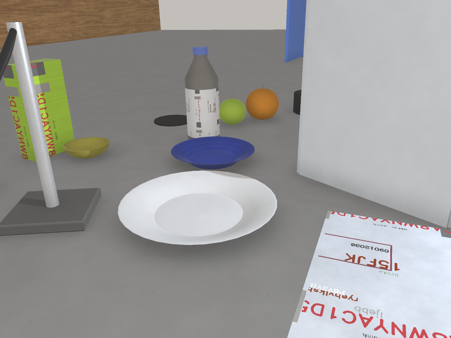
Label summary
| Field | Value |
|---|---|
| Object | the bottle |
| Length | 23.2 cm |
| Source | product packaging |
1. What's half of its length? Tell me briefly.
It works out to 11.6 cm.
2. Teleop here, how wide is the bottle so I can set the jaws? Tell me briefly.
The width across the bottle works out to 8.6 cm.
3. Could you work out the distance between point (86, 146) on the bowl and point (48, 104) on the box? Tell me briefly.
Between point (86, 146) on the bowl and point (48, 104) on the box, the distance is 14 cm.
